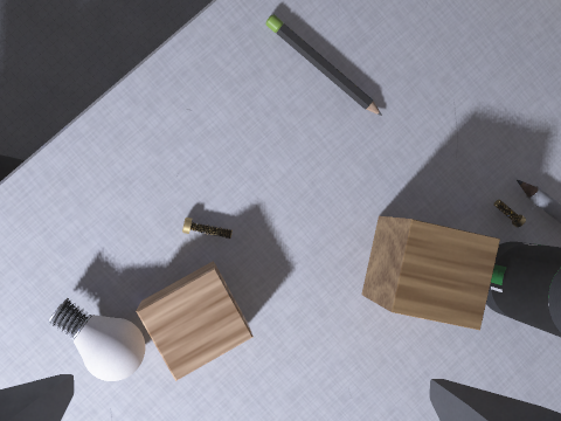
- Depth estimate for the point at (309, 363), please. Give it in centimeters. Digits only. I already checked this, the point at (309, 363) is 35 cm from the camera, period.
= 35
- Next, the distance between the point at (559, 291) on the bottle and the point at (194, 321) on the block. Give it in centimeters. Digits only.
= 20
